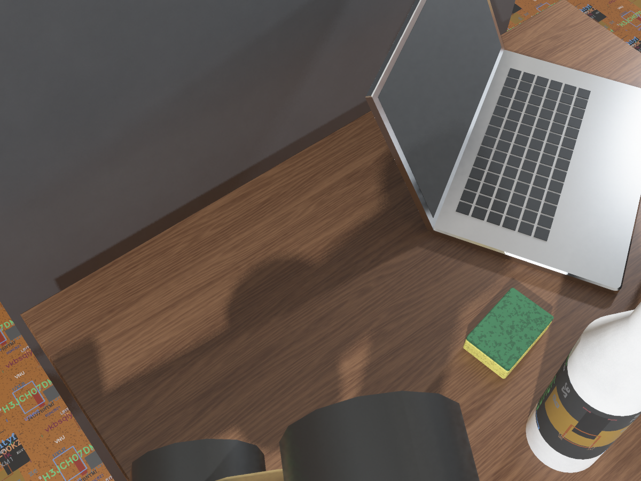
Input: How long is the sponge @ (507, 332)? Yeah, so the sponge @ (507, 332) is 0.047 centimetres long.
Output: It looks closer to 8.9 centimetres, so I'd double-check that 0.047 centimetres.
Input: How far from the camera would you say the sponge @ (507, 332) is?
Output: 83.4 centimetres.
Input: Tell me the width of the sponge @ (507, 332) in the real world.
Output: 5.7 centimetres.
